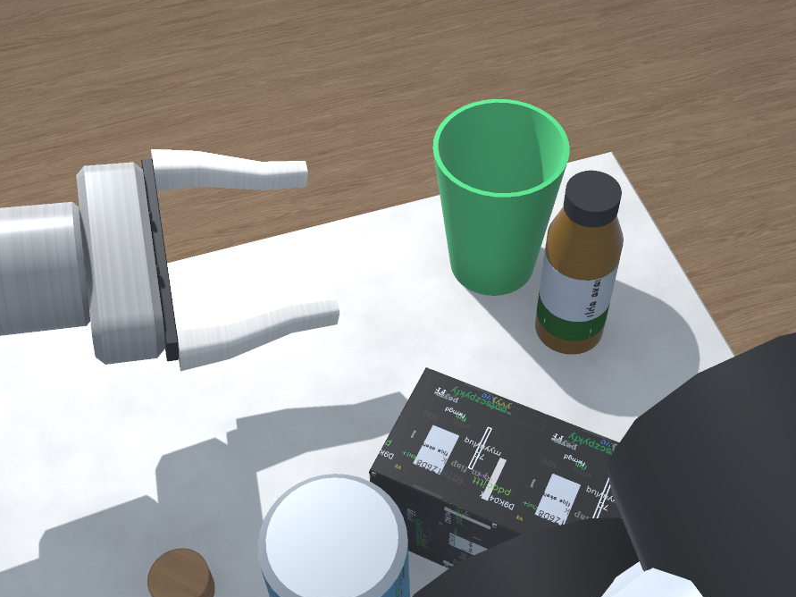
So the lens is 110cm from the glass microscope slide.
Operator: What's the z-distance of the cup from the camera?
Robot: Roughly 69cm from the viewpoint.
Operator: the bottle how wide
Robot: It's about 4cm across.
